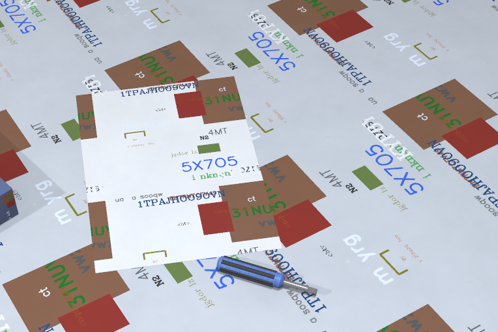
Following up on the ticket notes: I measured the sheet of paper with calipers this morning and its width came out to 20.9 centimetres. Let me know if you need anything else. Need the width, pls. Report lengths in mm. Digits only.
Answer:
209
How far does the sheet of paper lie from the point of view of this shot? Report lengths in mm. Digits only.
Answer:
1098
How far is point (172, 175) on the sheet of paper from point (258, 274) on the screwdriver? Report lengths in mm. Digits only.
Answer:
188
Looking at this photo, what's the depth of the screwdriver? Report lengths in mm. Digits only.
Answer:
980
